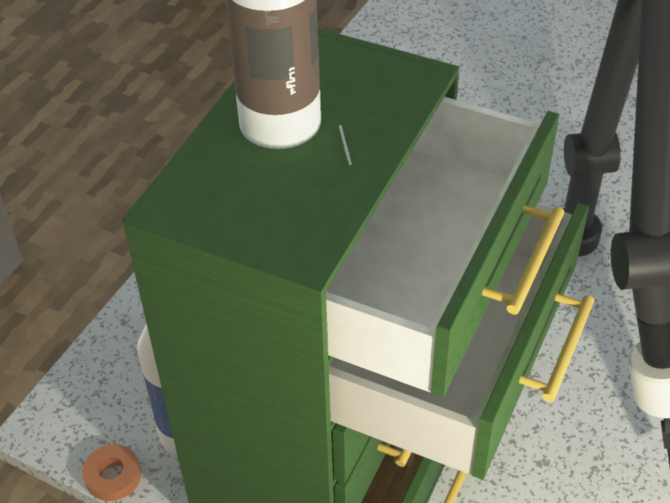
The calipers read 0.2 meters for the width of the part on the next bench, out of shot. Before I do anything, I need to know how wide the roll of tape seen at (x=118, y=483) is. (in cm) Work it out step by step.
Distance from the camera: about 138.4 cm
Endpoints: (84, 481), (138, 463)
Size in pixels = sqrt((138 - 84)^2 + (481 - 463)^2) = 57 px
Focal length: about 1110 px
Real size = distance from the camera * size in pixels / focal length = 138.4 * 57 / 1110 = 7.1 cm
